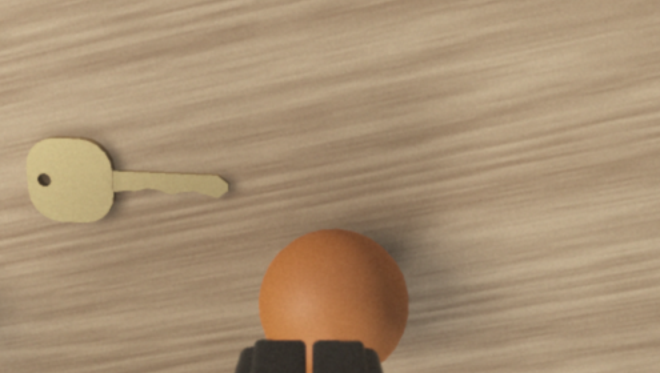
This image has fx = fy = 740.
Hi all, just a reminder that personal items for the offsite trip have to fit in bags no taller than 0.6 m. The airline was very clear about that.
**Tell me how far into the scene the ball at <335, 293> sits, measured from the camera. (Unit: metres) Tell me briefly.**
Close to 0.18 m.

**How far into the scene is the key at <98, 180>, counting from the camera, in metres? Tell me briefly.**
Roughly 0.21 m.

